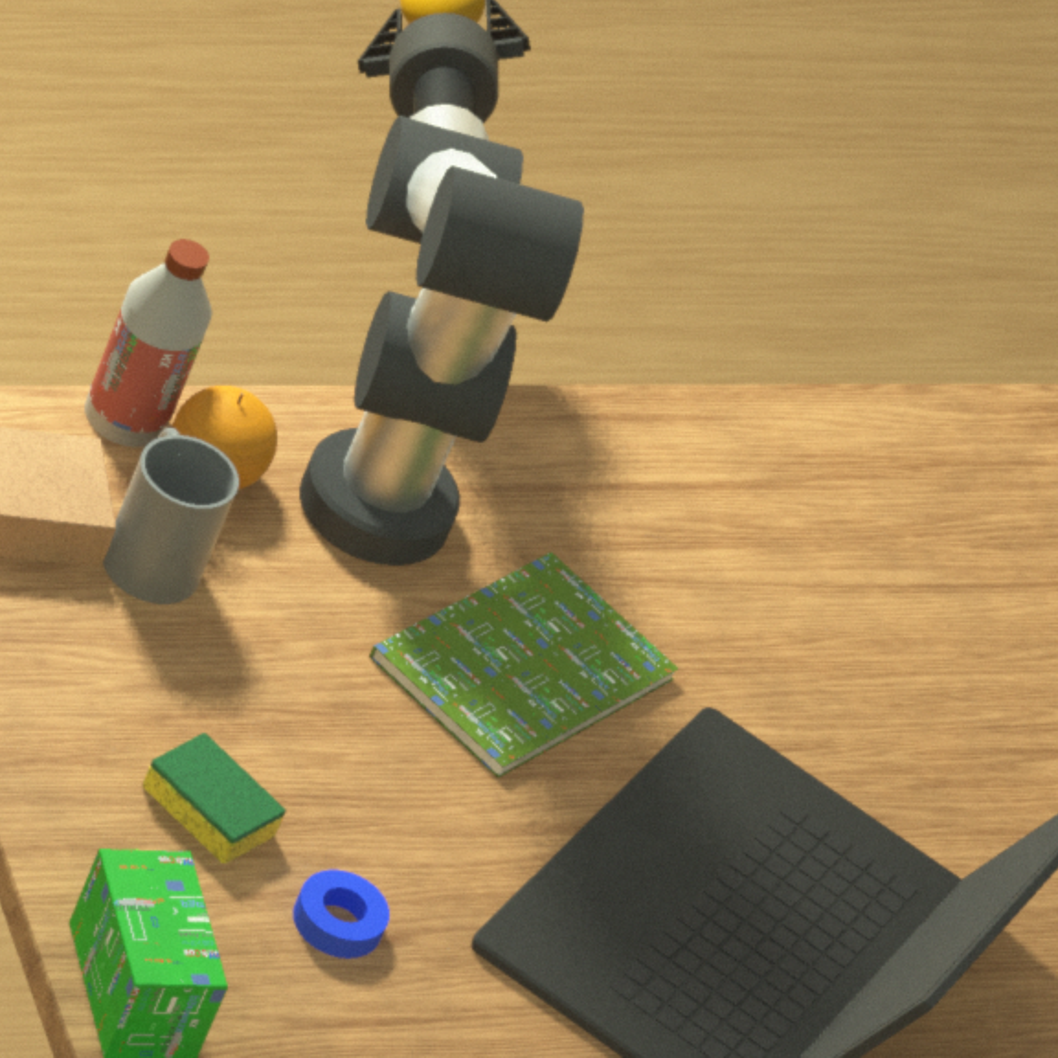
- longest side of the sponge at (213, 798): 0.09m
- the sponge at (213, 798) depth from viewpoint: 4.55m
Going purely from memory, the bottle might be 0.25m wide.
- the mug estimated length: 0.12m
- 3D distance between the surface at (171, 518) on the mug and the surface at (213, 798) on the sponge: 0.22m
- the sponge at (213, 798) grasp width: 0.06m
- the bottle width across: 0.06m
